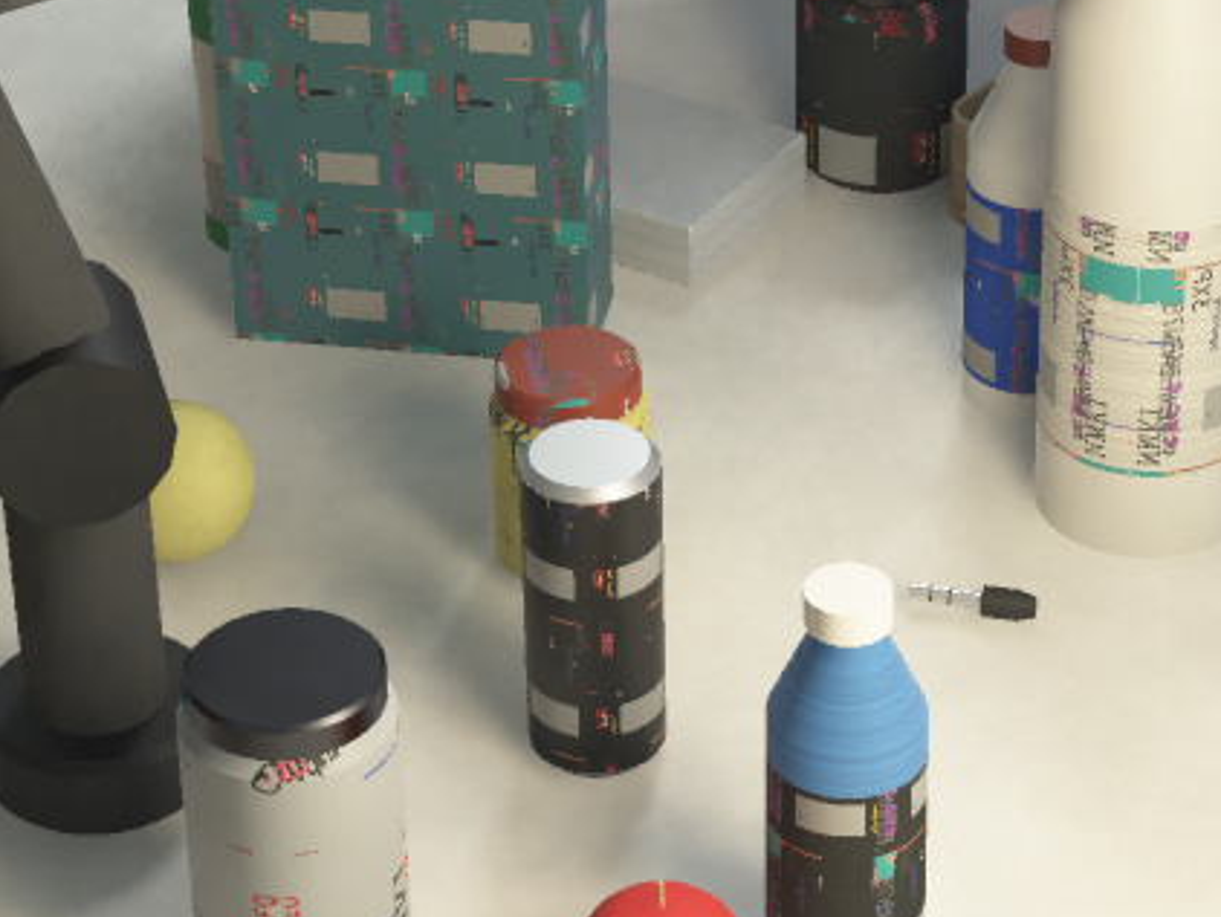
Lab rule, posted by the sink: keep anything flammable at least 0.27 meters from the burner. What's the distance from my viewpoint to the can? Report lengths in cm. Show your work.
Physical span ≈ 14.0 cm
Endpoints: (588, 420), (597, 776)
Span in pixels = √((597 − 588)² + (776 − 420)²) = 356 px
Focal length ≈ 4090 px
Depth = focal length × physical span / span in pixels = 4090 × 14.0 / 356 = 160.8 cm
